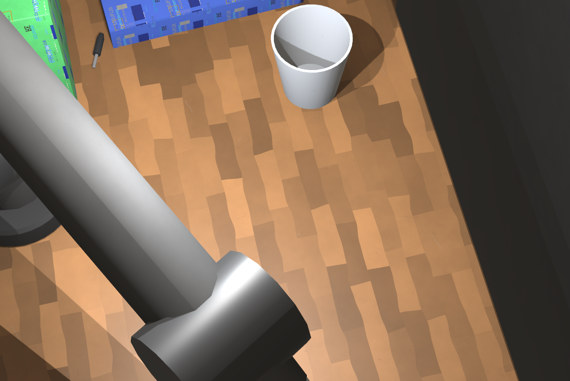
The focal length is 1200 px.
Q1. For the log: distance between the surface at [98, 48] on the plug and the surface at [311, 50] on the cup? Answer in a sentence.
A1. The distance is about 24.6 centimetres.

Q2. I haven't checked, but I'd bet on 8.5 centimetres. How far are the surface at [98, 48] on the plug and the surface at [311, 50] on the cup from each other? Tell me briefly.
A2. Just about 24.6 centimetres.

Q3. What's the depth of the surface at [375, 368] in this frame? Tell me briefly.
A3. 121.7 centimetres.

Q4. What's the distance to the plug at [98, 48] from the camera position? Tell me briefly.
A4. 138.4 centimetres, roughly.

